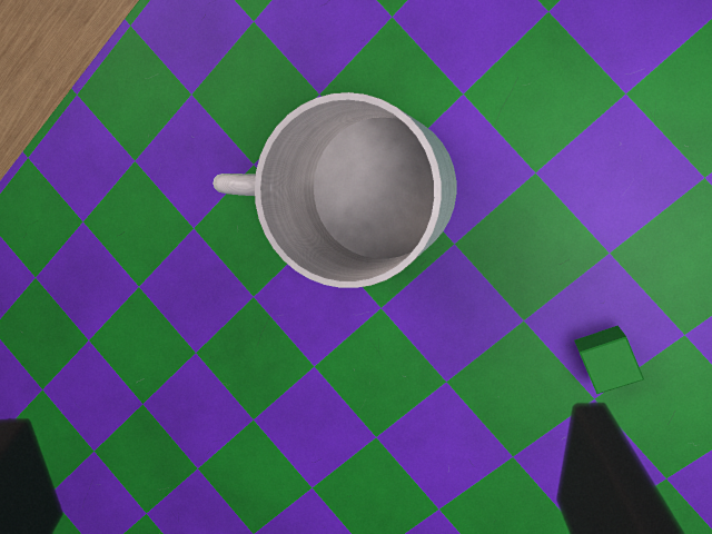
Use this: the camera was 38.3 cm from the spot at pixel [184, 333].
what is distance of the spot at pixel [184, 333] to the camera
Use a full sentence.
The spot at pixel [184, 333] is at a depth of 38.3 cm.

